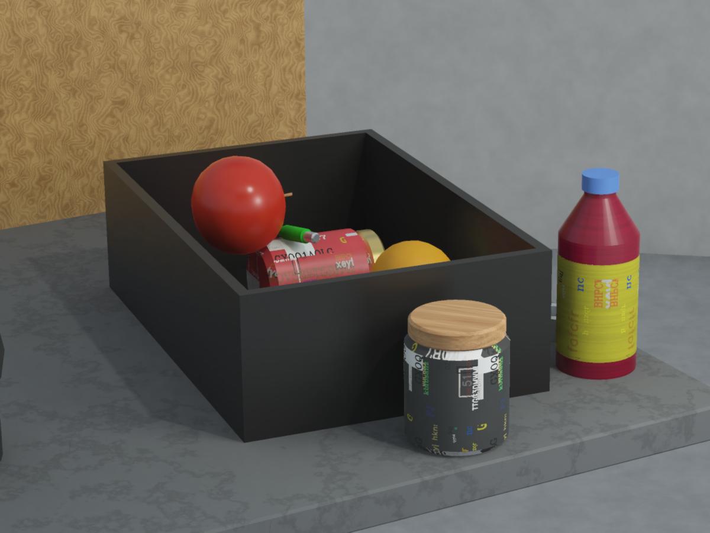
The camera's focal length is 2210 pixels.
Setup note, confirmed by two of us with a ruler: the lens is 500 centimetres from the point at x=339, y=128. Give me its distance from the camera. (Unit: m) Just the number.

5

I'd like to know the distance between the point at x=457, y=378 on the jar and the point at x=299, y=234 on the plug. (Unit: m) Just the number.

0.33

